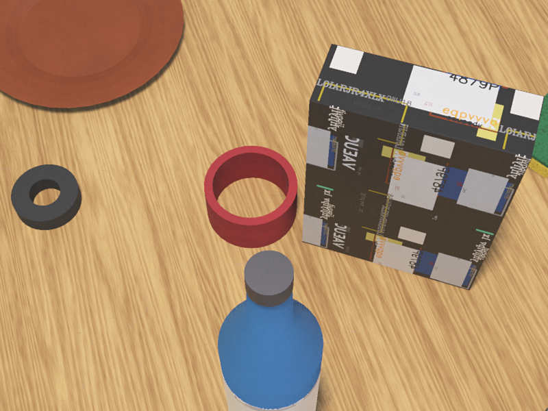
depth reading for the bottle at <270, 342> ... 21.8 inches
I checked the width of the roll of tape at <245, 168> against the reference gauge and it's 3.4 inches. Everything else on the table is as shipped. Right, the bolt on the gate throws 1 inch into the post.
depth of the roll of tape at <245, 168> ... 33.1 inches
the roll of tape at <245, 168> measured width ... 3.4 inches
